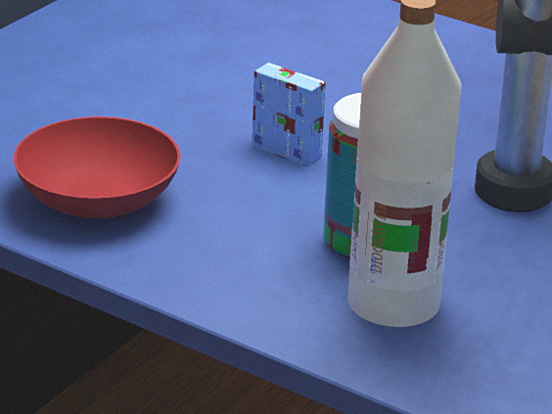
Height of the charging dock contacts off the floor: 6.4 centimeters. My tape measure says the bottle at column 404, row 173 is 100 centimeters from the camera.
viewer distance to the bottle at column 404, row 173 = 100 centimeters.
